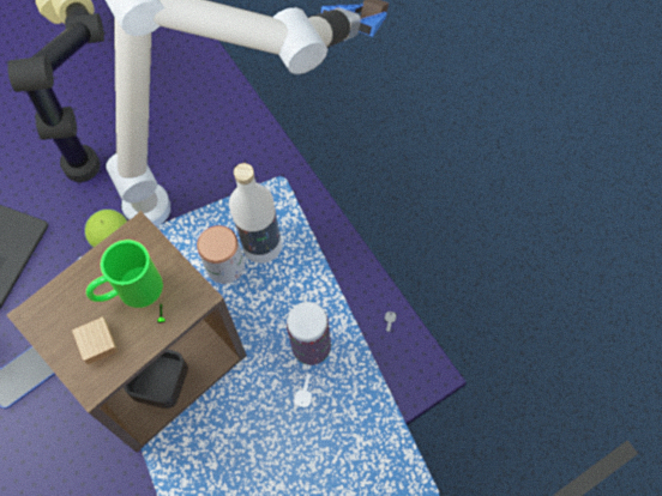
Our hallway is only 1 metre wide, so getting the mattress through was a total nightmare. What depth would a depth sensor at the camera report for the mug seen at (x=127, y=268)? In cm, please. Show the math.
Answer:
Real size ≈ 8.6 cm
Edges: (101, 269), (161, 278)
Size in the image = √((161 − 101)² + (278 − 269)²) = 61 px
Focal length ≈ 920 px
Distance from the camera = focal length × real size ÷ size in the image = 920 × 8.6 ÷ 61 = 129.7 cm
